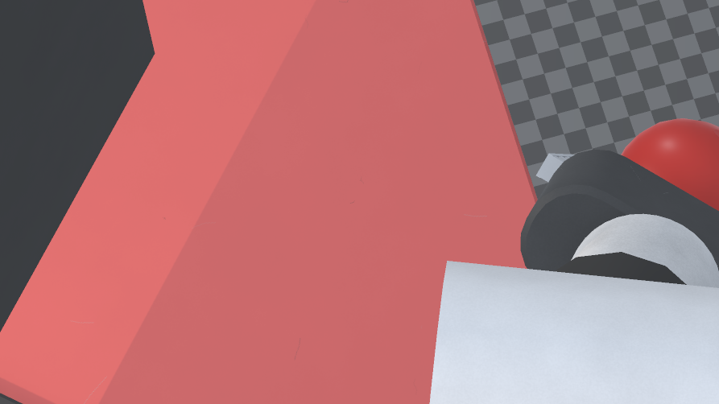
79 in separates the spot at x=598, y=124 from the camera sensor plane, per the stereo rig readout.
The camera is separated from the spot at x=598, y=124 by 79 in.
